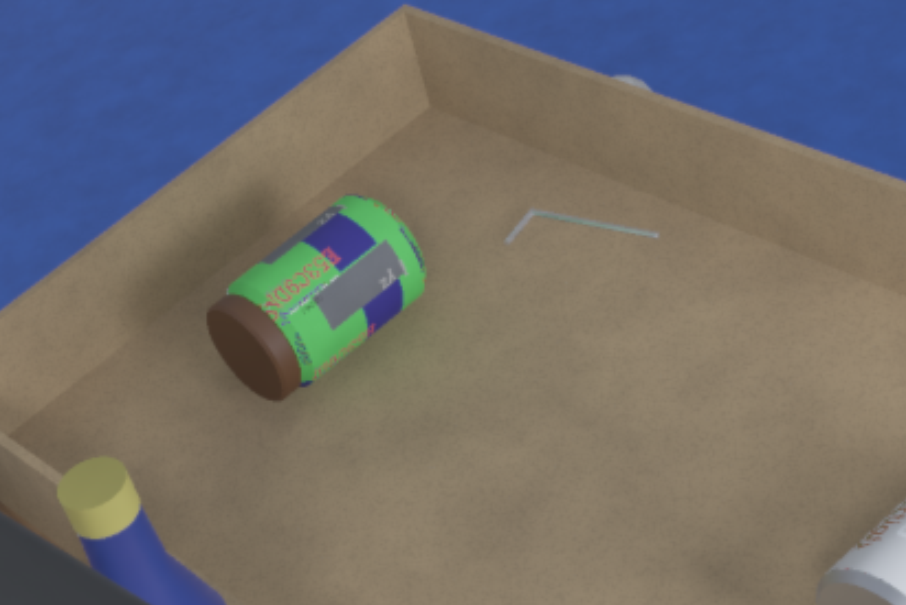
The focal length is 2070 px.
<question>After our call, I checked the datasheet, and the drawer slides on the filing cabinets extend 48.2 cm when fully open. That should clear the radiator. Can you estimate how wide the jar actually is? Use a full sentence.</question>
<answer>Width-wise, the jar comes in at 7.1 cm.</answer>
